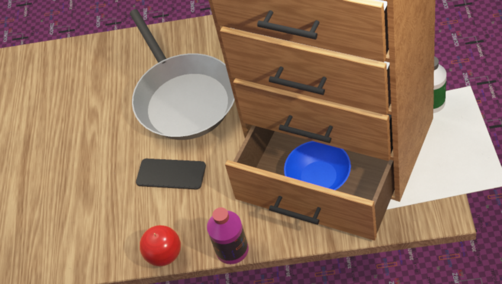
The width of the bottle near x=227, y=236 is 0.06 metres.
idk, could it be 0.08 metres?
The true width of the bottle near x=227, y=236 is 0.06 metres.
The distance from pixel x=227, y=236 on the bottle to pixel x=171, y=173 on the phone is 0.28 metres.
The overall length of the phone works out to 0.14 metres.
